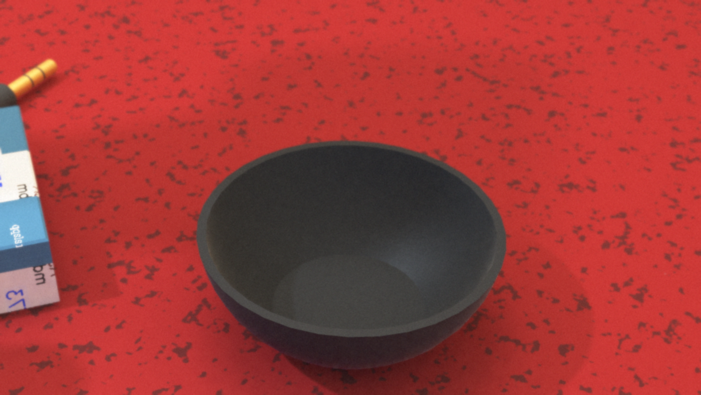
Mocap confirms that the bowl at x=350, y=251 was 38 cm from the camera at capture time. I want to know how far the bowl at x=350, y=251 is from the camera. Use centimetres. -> 38 cm.
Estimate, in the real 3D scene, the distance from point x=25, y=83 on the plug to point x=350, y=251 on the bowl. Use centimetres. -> 17.6 cm.
